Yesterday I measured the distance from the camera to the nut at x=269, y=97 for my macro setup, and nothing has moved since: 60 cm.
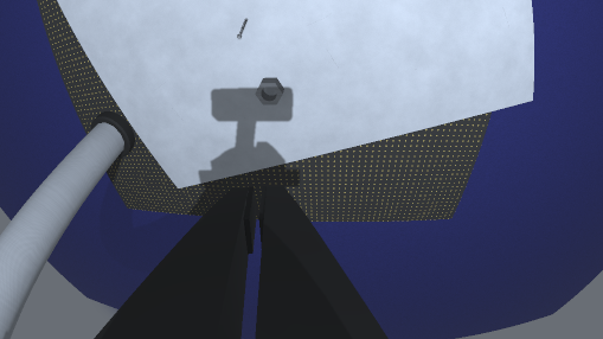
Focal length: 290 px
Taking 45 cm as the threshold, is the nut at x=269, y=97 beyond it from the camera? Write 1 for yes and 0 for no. 1
